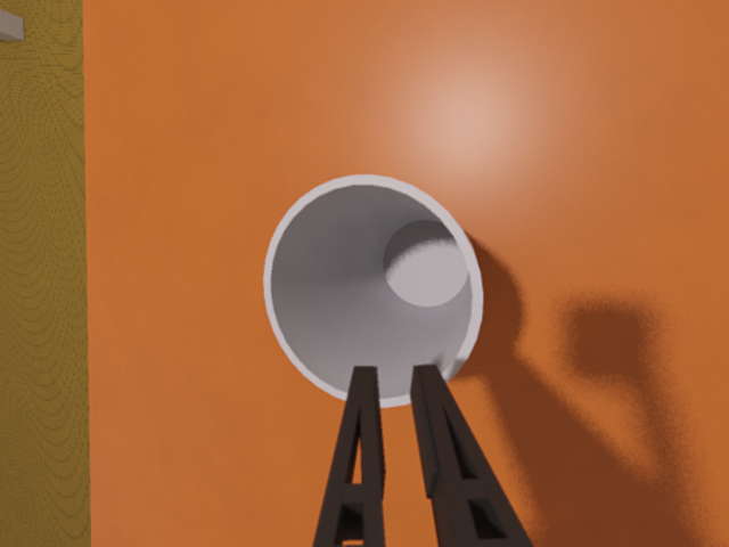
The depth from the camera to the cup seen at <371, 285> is 8 inches.
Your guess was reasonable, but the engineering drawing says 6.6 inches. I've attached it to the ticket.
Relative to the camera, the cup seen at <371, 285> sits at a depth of 6.6 inches.
